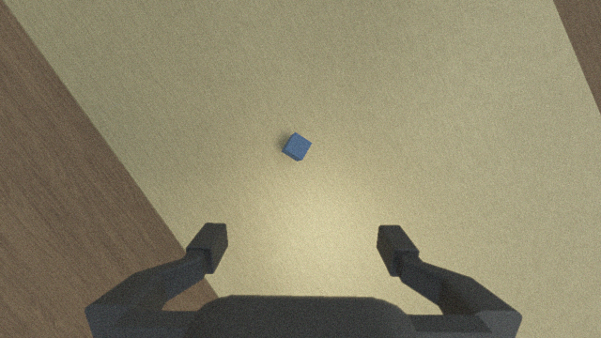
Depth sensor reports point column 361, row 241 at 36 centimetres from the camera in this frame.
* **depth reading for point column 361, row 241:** 36 centimetres
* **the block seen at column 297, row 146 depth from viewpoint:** 30.8 centimetres
